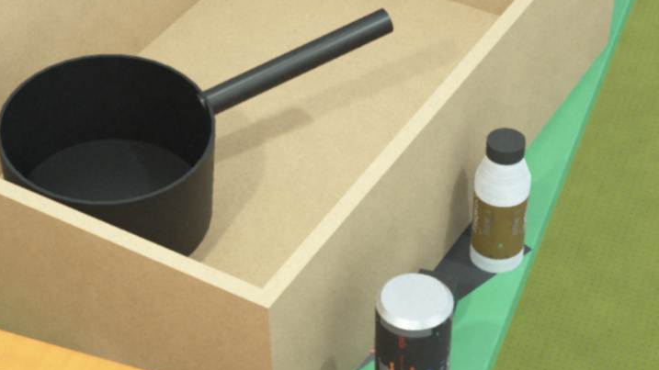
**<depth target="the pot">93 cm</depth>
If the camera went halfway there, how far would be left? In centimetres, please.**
That comes to 46.5 cm.

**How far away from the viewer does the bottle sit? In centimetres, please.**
It's 84.8 cm away.

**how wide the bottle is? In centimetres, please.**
3.2 cm

